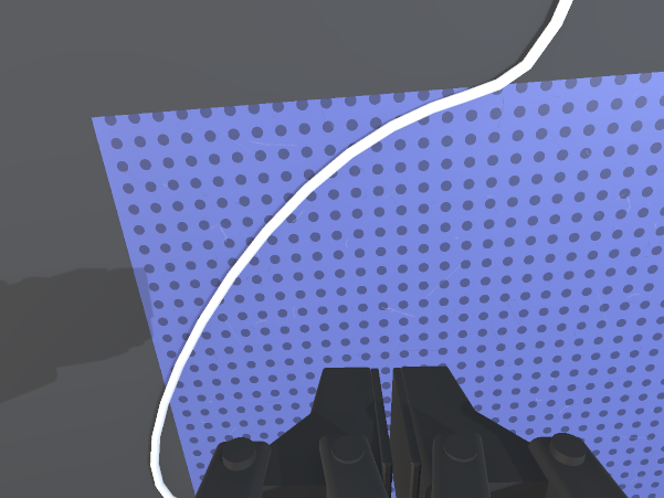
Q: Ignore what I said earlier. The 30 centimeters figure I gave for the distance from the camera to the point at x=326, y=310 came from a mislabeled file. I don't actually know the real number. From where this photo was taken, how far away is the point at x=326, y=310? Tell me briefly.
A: It's 22.1 centimeters away.
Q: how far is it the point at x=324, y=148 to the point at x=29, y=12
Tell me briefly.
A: My estimate is 11.1 centimeters.
